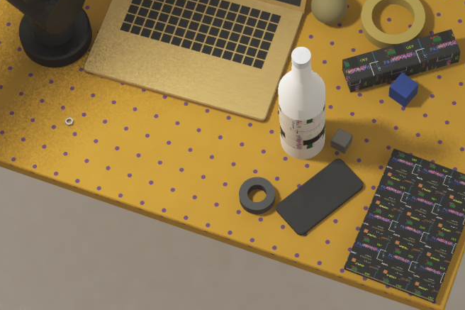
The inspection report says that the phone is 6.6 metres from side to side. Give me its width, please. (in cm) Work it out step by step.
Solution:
6.6 metres can't be right, so I'll go by the picture.
Distance from the camera ≈ 264.3 cm
Edges: (307, 181), (332, 212)
Size in the image = √((332 − 307)² + (212 − 181)²) = 40 px
Focal length ≈ 1580 px
Real size = distance from the camera × size in the image ÷ focal length = 264.3 × 40 ÷ 1580 = 6.7 cm
